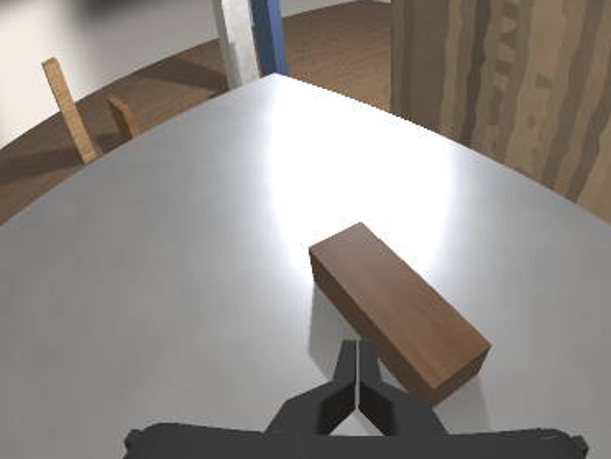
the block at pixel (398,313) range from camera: 0.214 metres
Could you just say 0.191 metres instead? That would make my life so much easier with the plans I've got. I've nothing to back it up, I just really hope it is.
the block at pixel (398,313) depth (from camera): 0.214 metres
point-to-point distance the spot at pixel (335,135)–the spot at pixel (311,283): 0.209 metres
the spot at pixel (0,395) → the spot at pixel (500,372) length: 0.378 metres
